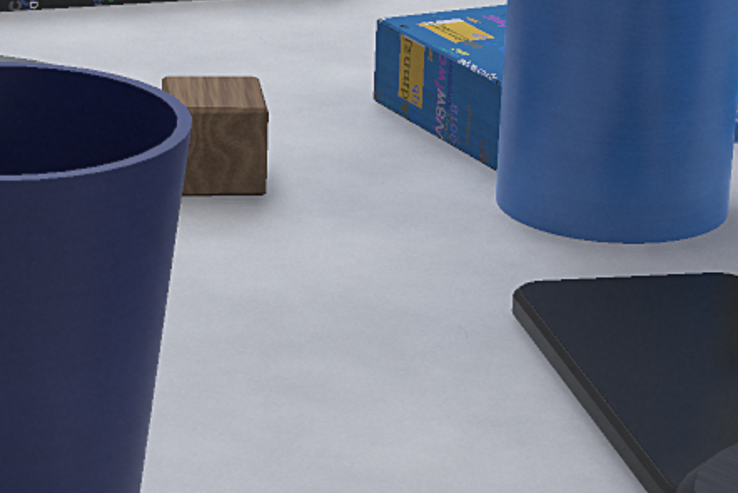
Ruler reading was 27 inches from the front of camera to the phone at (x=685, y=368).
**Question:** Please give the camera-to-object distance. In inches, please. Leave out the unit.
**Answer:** 27

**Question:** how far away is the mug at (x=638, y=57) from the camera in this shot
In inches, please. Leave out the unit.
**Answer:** 30.3

